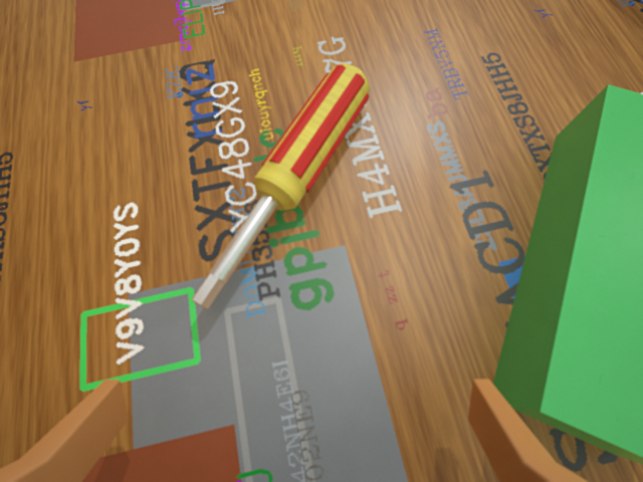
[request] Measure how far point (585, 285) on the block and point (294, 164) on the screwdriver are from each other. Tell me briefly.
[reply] 9 cm
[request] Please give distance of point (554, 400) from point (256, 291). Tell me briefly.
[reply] 8.8 cm or so.
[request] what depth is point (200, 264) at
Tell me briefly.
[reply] Around 12 cm.
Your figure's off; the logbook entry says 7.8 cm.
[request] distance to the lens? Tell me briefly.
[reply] Based on your figure, 7.8 cm.
